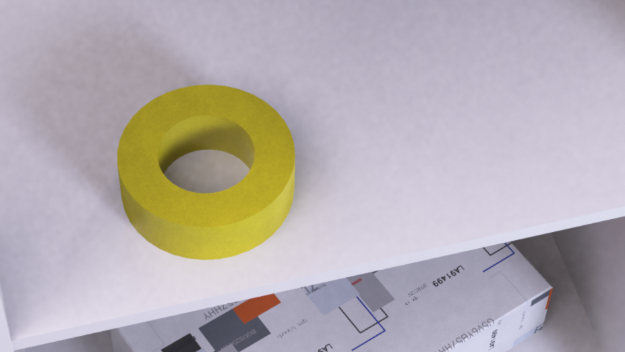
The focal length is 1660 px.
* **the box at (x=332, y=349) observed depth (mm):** 722
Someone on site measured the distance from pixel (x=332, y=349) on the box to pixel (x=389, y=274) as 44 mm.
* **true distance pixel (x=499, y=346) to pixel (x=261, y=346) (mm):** 106
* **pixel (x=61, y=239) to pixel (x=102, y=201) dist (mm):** 19
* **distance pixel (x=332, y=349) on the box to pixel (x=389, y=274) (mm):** 44
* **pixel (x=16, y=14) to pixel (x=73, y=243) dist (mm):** 98
